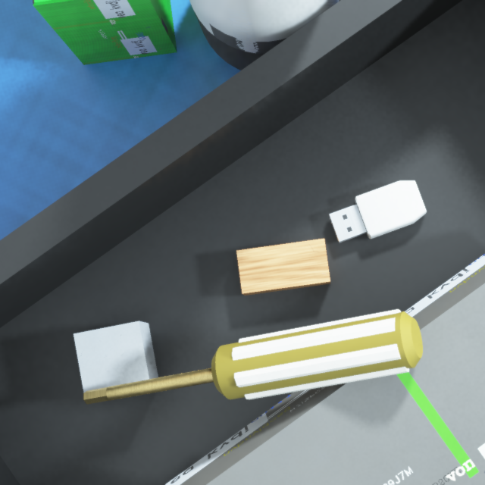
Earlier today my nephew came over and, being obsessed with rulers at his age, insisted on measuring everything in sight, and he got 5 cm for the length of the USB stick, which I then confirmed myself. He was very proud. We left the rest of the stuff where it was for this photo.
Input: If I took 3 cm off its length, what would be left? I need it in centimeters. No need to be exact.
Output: 2 cm
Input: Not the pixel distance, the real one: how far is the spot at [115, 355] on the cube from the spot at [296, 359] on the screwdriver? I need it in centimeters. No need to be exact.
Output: 11 cm
